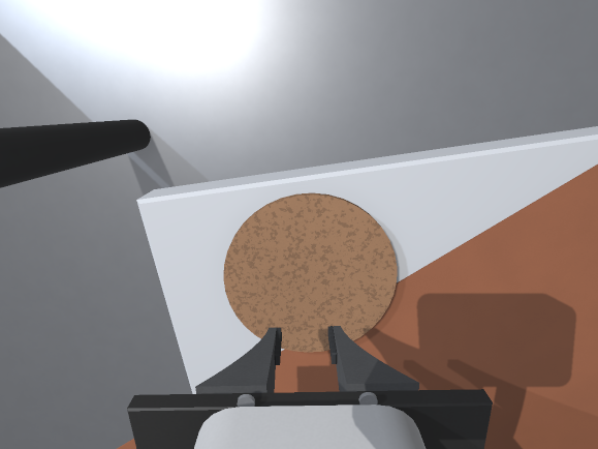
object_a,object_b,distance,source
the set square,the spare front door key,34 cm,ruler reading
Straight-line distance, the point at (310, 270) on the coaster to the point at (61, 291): 134.9 cm.
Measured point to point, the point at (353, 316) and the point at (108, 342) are 137.4 cm apart.
